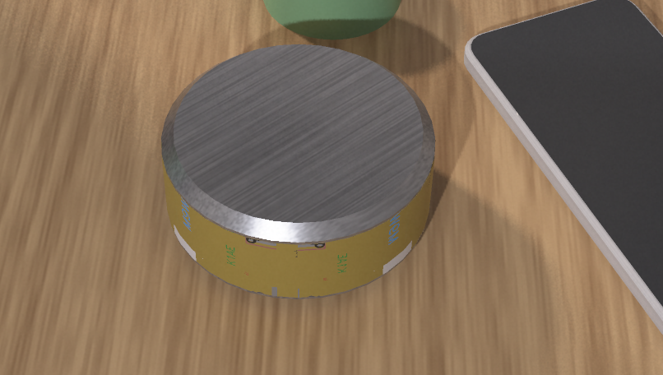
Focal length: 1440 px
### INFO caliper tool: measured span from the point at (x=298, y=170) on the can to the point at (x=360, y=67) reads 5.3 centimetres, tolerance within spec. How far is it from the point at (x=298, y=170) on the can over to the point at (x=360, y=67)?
5.3 centimetres

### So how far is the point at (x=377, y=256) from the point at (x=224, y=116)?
6.9 centimetres

